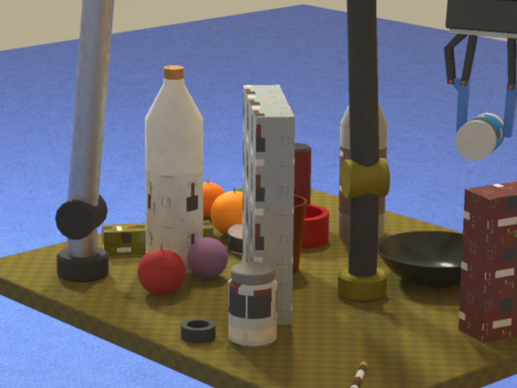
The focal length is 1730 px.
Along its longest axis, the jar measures 0.12 m.
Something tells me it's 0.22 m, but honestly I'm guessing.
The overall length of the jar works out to 0.12 m.
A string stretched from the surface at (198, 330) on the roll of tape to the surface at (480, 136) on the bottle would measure 0.58 m.
